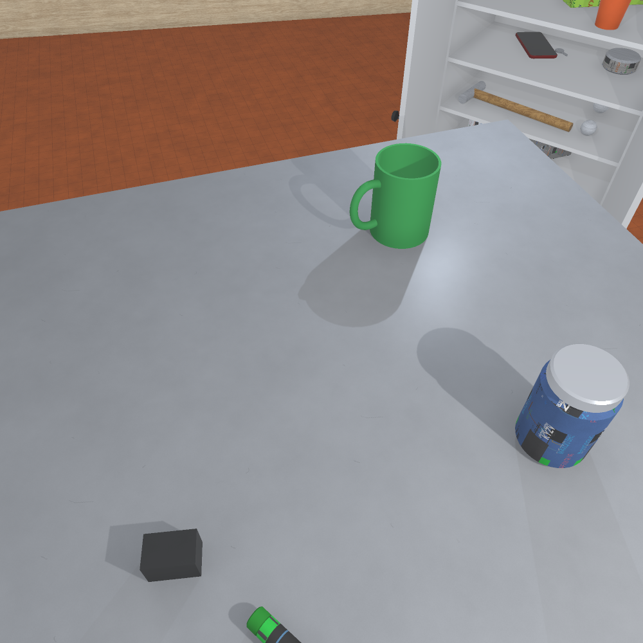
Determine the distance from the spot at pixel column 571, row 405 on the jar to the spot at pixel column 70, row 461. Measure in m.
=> Approximately 0.432 metres
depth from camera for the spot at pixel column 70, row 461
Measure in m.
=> Approximately 0.508 metres
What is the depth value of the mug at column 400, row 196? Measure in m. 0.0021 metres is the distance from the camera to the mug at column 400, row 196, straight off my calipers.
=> It looks closer to 0.643 metres, so I'd double-check that 0.0021 metres.
